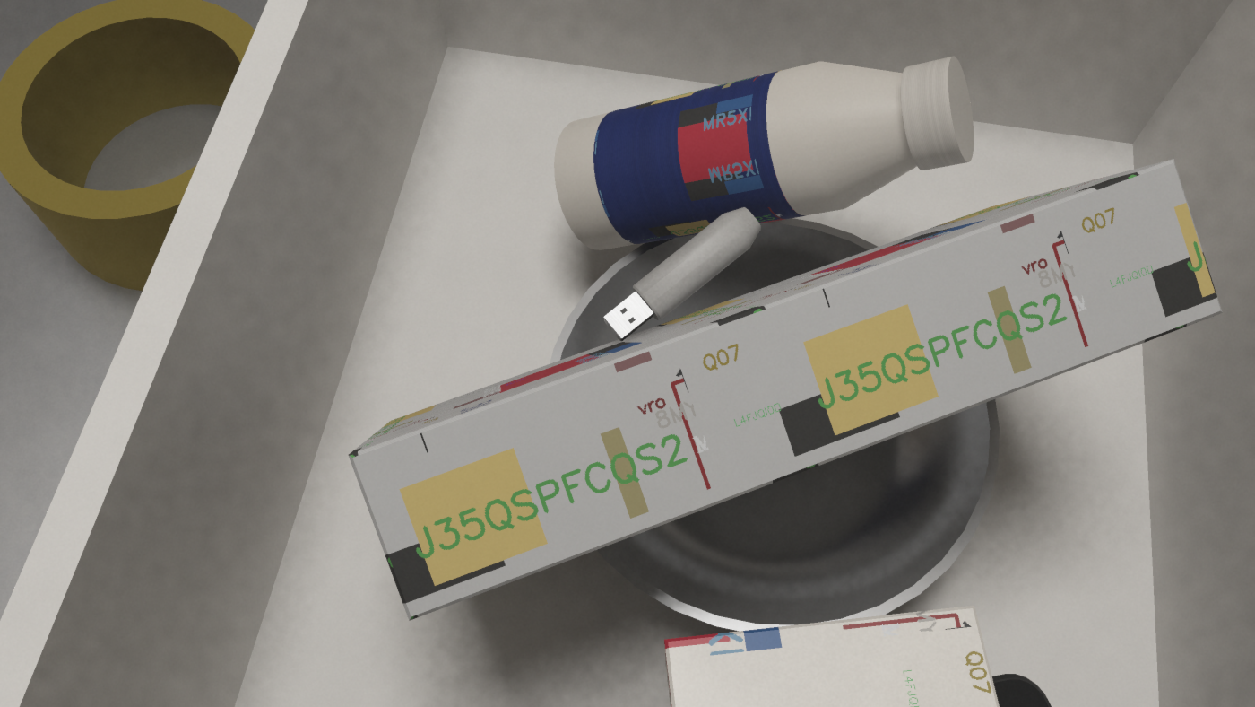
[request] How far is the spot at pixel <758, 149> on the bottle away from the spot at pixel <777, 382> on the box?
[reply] Estimated: 10.1 cm.
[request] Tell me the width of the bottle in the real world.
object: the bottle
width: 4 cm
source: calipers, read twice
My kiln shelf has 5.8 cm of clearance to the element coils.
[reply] 4 cm, going by the figure you gave.
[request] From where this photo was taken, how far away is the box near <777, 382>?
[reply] The depth is 21.8 cm.
